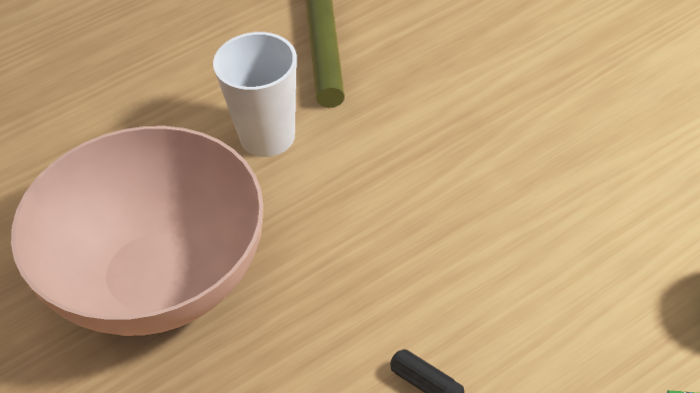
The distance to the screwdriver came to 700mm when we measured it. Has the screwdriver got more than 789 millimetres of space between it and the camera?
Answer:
No
